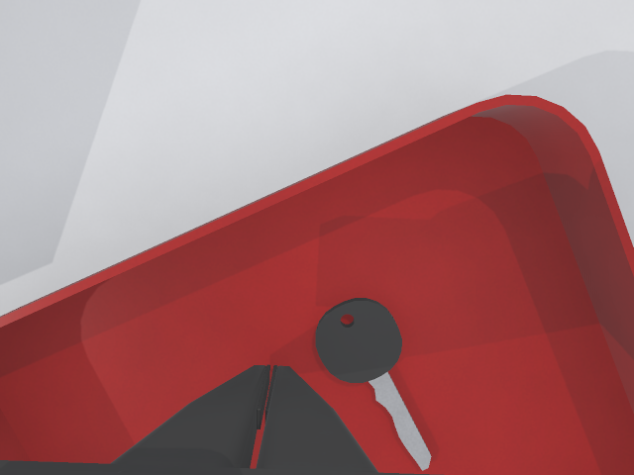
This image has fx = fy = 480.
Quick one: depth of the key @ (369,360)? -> 13.8cm
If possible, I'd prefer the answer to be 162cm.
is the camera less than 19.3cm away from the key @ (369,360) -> yes
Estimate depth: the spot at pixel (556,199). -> 13.1cm
